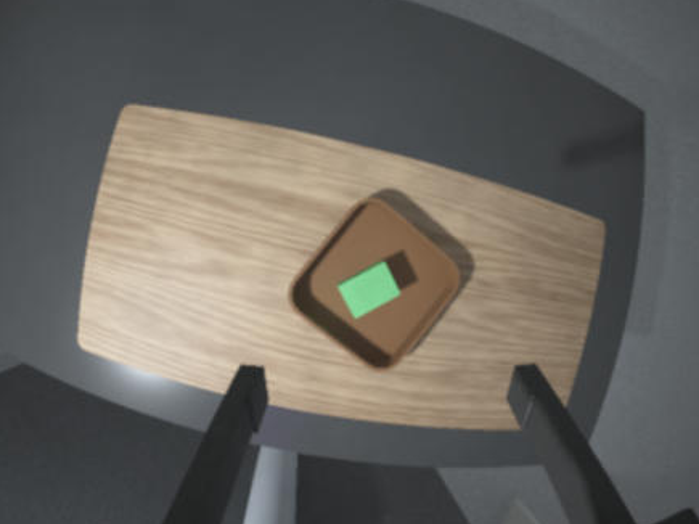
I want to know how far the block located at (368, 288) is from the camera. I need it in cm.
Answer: 34.3
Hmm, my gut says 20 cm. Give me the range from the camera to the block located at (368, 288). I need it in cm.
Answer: 34.3
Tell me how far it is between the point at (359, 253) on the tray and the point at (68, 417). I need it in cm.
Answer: 84.8
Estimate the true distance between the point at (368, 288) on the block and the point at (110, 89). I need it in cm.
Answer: 37.6
